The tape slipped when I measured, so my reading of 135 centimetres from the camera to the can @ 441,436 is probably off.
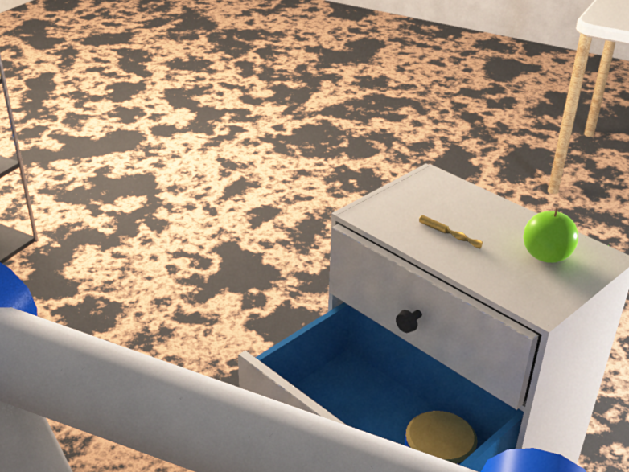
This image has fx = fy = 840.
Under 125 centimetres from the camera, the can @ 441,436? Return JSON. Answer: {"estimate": true}
